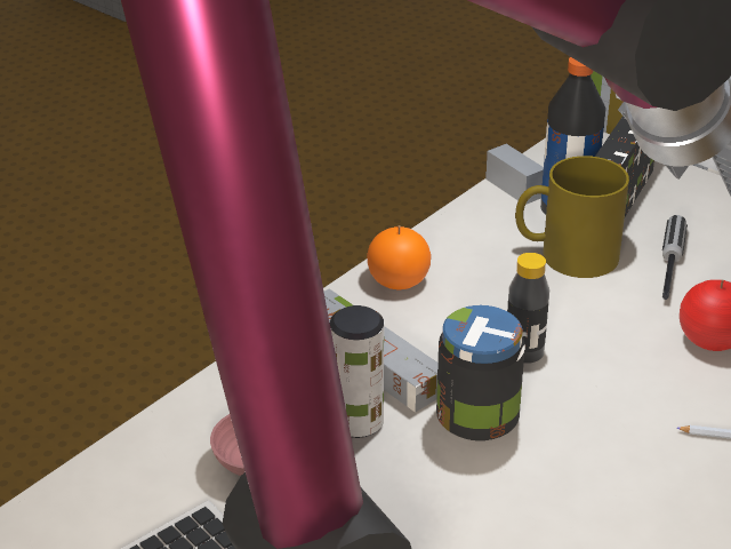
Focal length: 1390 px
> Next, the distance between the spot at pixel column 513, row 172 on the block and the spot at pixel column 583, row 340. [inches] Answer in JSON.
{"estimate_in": 12}
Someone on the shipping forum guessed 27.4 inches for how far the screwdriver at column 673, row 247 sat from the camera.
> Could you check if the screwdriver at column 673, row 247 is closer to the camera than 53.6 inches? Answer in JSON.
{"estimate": false}
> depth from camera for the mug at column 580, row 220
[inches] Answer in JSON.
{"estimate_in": 62.8}
